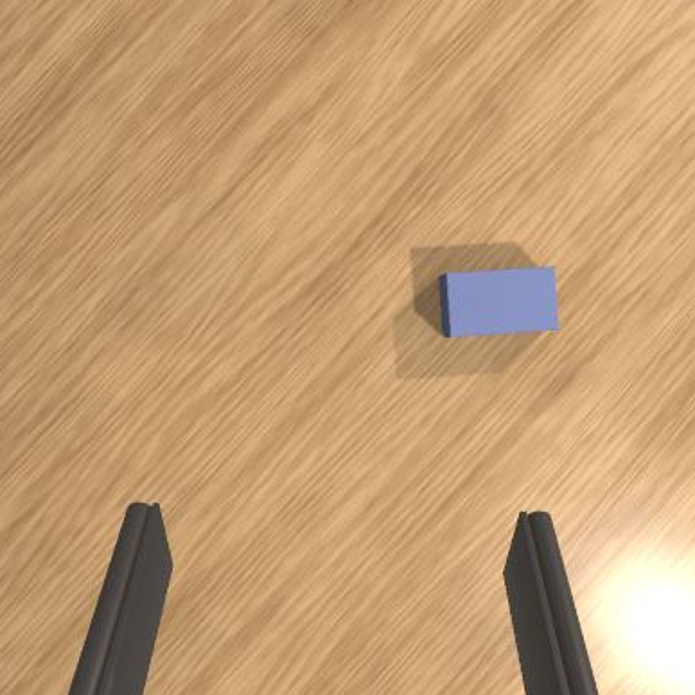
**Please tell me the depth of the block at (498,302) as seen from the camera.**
It's about 295 mm away.

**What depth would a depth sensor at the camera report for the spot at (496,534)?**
Roughly 316 mm.

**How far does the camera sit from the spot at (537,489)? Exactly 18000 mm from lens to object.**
I think there's been a mix-up: it looks like 316 mm, not 18000 mm.

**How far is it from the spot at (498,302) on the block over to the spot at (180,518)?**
It's about 169 mm.

